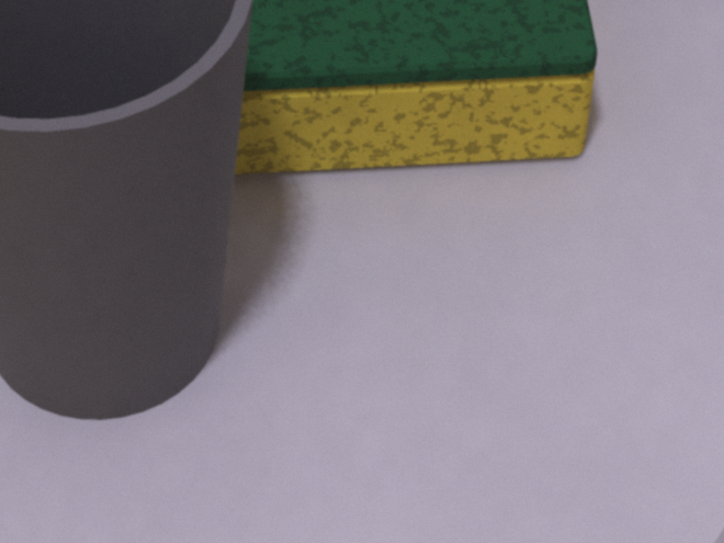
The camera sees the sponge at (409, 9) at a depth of 501 mm.
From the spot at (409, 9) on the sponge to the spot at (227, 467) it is 117 mm.
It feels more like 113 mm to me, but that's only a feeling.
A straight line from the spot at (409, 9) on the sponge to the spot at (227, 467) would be 117 mm long.
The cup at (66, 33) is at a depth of 456 mm.
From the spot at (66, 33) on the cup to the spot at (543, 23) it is 114 mm.
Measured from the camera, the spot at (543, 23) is 498 mm away.
